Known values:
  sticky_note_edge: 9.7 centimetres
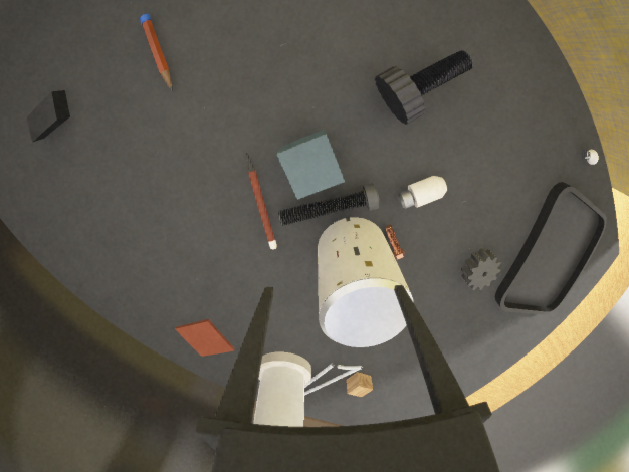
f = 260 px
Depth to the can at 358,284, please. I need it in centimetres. 17.2
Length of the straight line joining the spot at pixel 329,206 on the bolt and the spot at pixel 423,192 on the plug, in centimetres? 9.1
